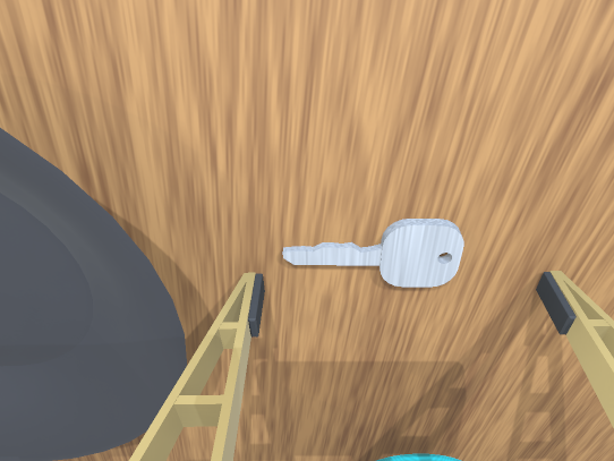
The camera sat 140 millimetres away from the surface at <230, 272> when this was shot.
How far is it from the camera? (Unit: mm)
140 millimetres

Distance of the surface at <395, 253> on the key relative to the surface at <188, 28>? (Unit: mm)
About 80 millimetres

